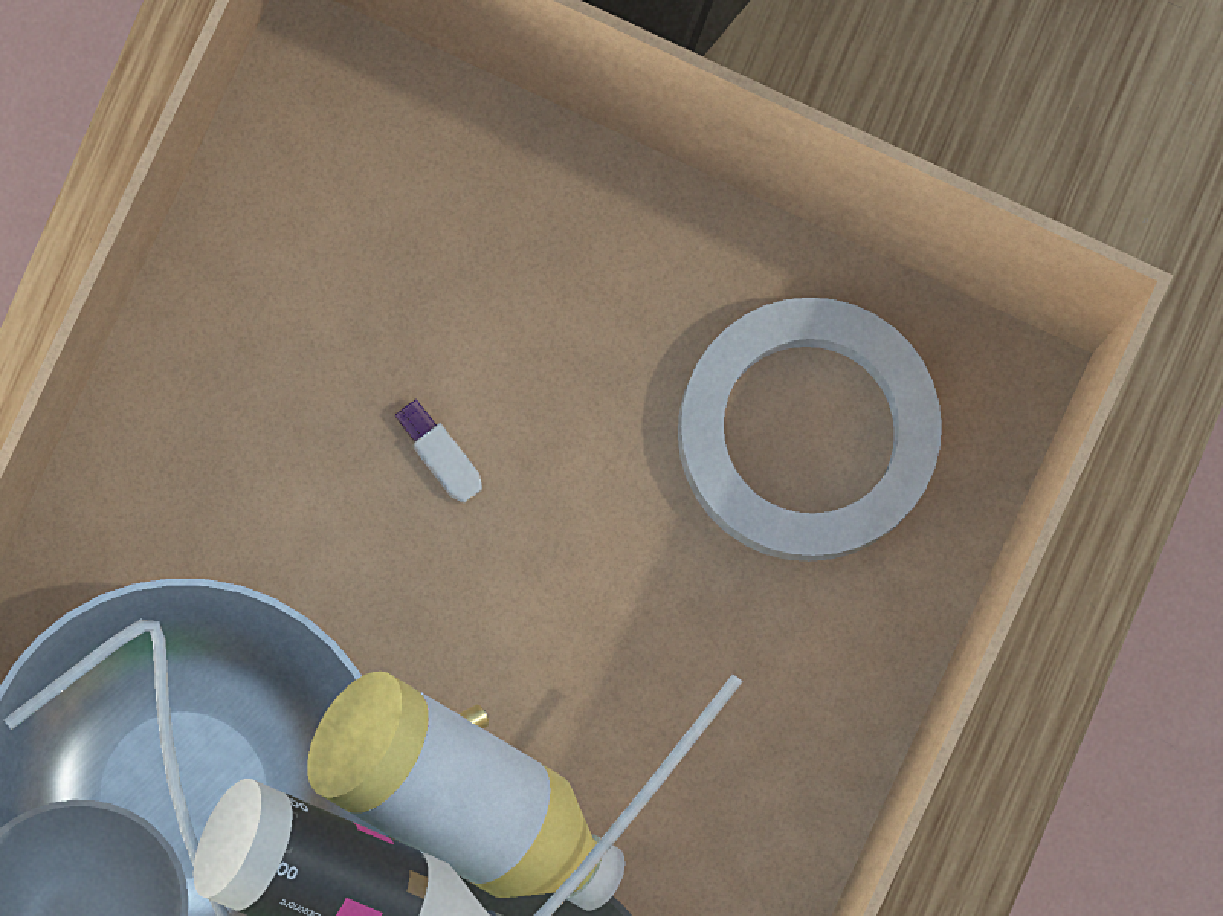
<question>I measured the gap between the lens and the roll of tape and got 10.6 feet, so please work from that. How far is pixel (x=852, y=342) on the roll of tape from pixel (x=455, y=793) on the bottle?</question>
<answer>Straight line: 1 foot.</answer>
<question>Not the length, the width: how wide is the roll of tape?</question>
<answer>0.4 feet wide.</answer>
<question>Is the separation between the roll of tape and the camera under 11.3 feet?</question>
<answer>yes</answer>
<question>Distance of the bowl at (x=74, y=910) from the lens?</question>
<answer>10.4 feet.</answer>
